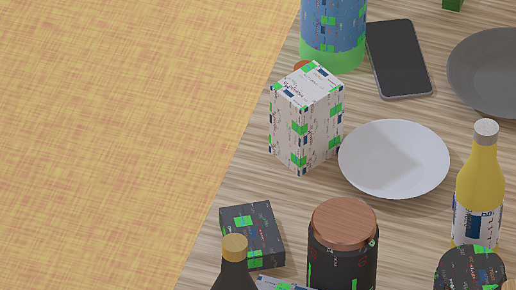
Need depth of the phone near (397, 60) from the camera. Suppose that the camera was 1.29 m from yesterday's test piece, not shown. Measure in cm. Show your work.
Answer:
Physical span ≈ 7.2 cm
Opposite edges: (372, 67), (422, 52)
Span in the image = √((422 − 372)² + (67 − 52)²) = 52 px
Focal length ≈ 2700 px
Distance from the camera = focal length × physical span / span in the image = 2700 × 7.2 / 52 = 373.8 cm
